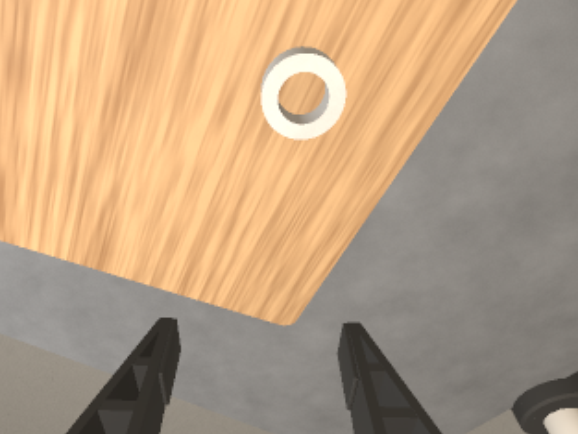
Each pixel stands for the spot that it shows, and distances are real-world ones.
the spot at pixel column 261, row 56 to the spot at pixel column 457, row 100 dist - 135 millimeters.
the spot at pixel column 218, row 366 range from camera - 429 millimeters.
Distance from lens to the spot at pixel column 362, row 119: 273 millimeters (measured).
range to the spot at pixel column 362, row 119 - 273 millimeters.
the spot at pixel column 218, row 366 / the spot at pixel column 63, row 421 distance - 1486 millimeters.
